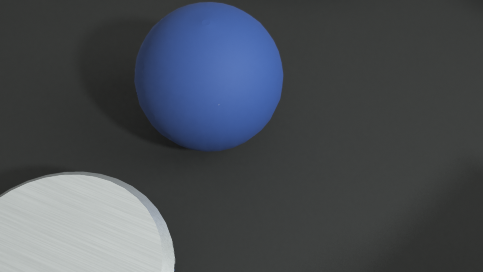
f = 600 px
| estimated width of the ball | 64 millimeters. |
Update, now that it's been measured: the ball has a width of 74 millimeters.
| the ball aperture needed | 74 millimeters. |
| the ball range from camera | 275 millimeters. |
